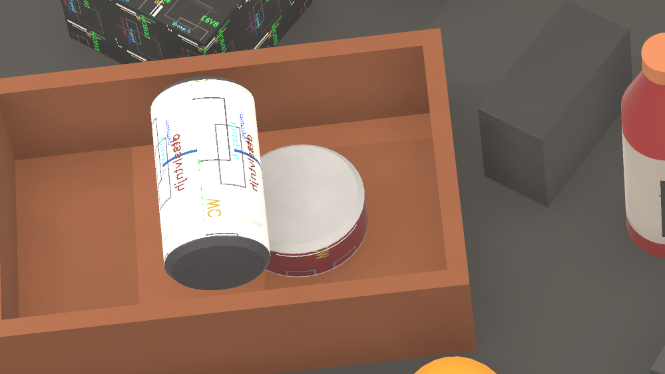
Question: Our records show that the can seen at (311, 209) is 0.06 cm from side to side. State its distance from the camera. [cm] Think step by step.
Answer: 0.06 cm can't be right, so I'll go by the picture.
True span ≈ 6.4 cm
Edges: (266, 212), (367, 208)
Apparent span = √((367 - 266)² + (212 - 208)²) = 101 px
Focal length ≈ 3600 px
Distance = focal length × true span / apparent span = 3600 × 6.4 / 101 = 228.1 cm
